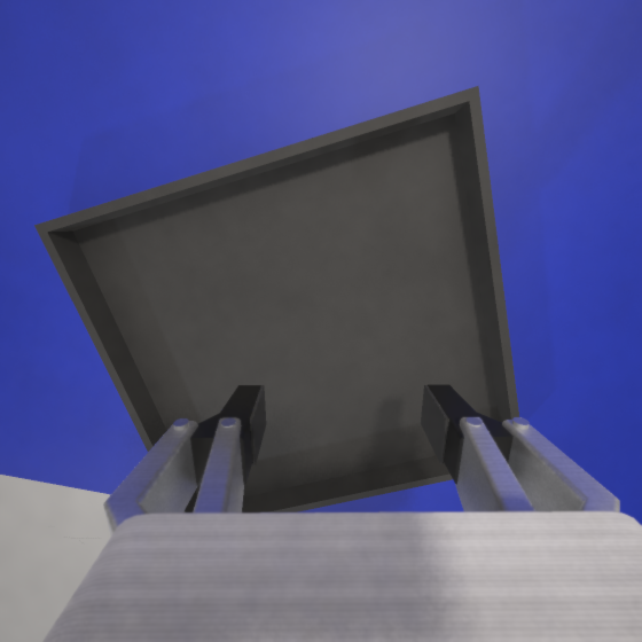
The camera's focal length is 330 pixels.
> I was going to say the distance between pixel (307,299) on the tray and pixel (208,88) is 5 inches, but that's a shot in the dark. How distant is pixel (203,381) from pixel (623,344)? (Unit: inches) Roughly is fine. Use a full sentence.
A string stretched from pixel (623,344) to pixel (203,381) would measure 9 inches.
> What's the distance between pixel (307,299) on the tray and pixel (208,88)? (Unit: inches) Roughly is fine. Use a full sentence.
Measured in 3D, the distance from pixel (307,299) on the tray to pixel (208,88) is 4 inches.
